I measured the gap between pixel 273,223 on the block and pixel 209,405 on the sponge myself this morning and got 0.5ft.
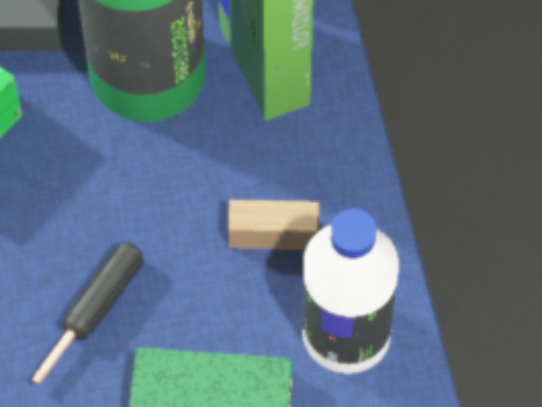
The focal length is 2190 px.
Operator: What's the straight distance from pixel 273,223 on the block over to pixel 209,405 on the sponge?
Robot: 0.5ft.
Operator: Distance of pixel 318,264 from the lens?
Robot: 5.1ft.
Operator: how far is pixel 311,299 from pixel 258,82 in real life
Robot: 0.7ft.
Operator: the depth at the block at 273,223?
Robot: 5.5ft.
